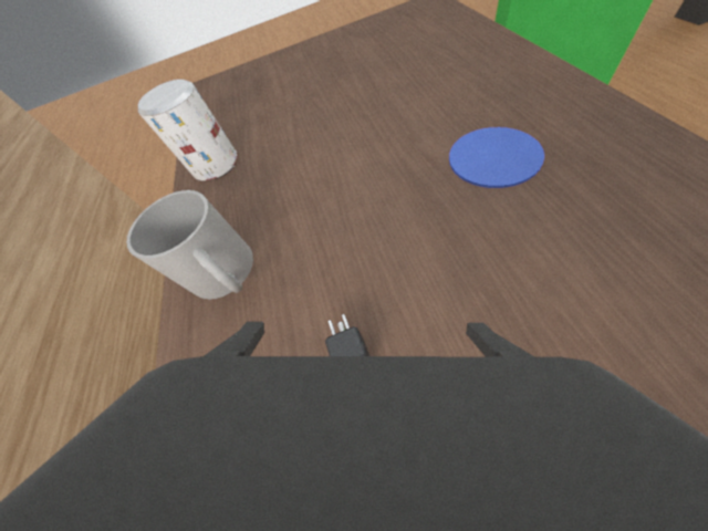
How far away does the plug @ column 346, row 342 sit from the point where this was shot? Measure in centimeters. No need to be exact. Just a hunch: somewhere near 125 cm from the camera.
22
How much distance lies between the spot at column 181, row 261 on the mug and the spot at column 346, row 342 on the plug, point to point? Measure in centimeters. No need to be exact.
16
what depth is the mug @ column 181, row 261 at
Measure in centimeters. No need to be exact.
25
